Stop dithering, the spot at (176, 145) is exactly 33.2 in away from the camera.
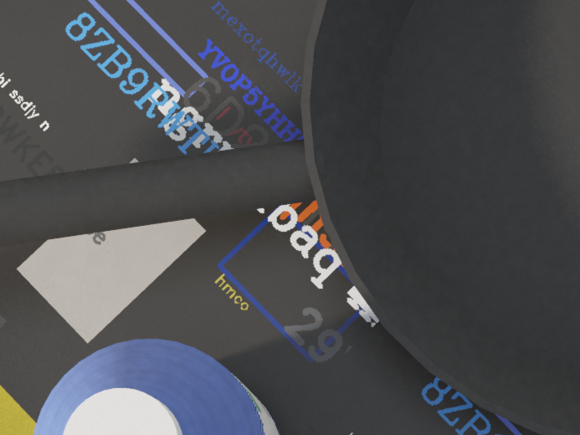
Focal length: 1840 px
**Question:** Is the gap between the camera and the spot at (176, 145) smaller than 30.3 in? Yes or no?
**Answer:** no

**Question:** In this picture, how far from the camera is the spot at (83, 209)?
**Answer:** 30.2 in

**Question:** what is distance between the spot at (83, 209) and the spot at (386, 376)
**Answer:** 6.2 in

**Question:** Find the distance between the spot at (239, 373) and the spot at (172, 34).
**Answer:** 6.3 in

